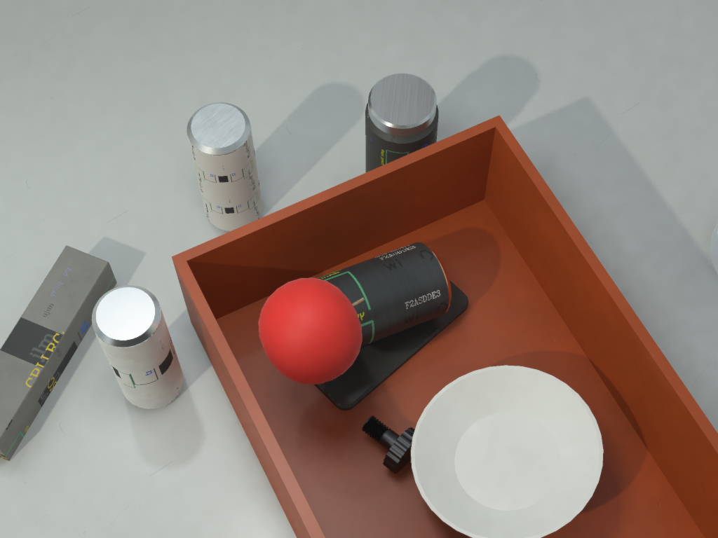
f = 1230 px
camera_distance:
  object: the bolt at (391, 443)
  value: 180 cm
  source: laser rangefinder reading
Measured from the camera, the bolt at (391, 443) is 180 cm away.
